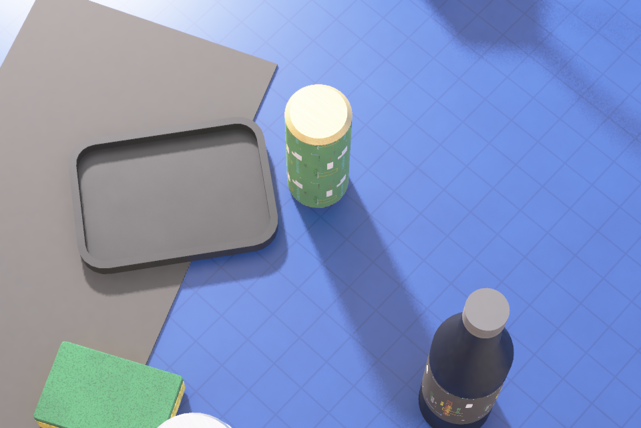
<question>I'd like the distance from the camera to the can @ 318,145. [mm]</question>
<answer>1113 mm.</answer>
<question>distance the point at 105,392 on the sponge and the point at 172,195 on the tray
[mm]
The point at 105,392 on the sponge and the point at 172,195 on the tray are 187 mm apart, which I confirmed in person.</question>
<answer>According to the information above, 187 mm.</answer>
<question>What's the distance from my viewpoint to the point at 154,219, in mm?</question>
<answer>The depth is 1220 mm.</answer>
